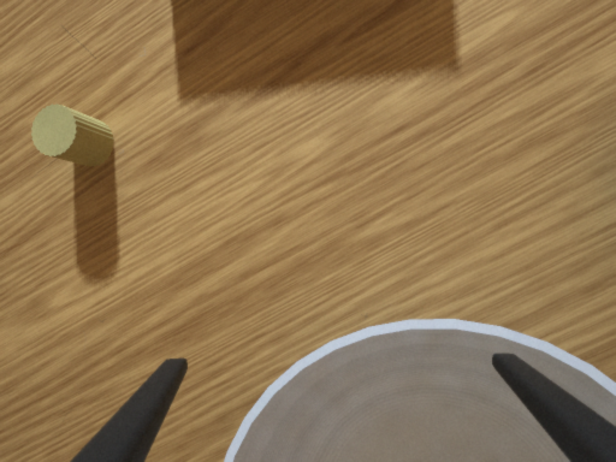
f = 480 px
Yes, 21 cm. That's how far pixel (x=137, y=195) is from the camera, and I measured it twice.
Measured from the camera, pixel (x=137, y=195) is 21 cm away.
